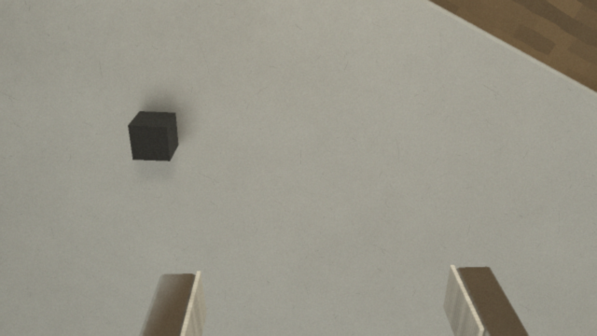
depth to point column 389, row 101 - 336 mm.
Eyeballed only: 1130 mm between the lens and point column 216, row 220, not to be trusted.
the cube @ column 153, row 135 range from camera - 321 mm.
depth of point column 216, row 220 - 386 mm.
